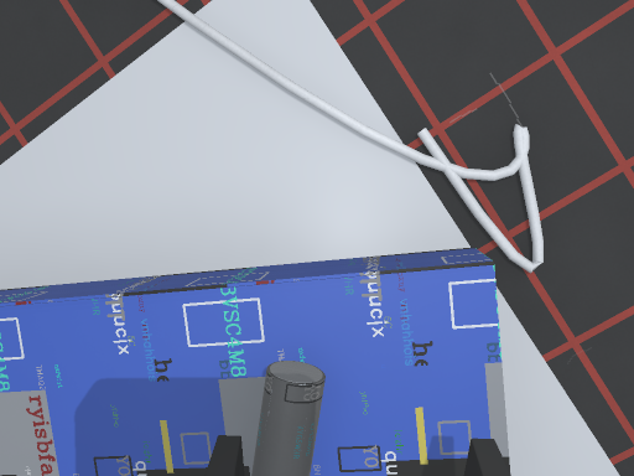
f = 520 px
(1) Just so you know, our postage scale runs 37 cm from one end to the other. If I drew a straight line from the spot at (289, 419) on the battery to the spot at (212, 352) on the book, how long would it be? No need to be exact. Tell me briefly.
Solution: roughly 4 cm
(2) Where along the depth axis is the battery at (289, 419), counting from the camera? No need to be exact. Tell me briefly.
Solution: About 15 cm from the camera.
